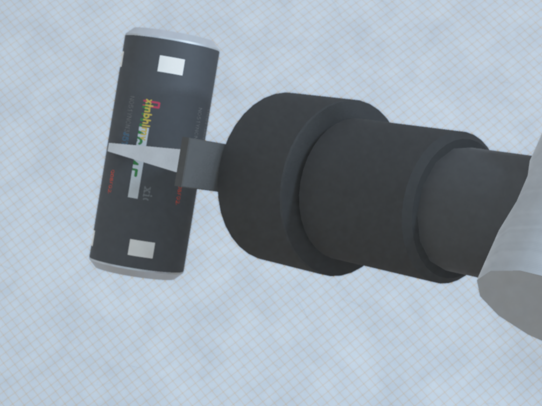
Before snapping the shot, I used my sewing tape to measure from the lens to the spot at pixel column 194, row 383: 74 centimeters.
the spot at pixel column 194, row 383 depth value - 74 centimeters.
